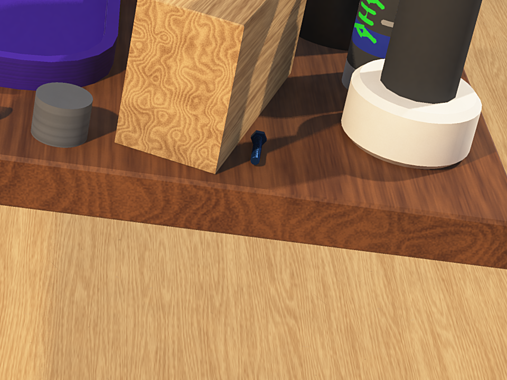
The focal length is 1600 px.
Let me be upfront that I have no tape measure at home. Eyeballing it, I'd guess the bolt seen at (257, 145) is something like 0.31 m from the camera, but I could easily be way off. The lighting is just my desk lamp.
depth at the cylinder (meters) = 0.825
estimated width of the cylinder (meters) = 0.029
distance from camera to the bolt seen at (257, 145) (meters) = 0.864
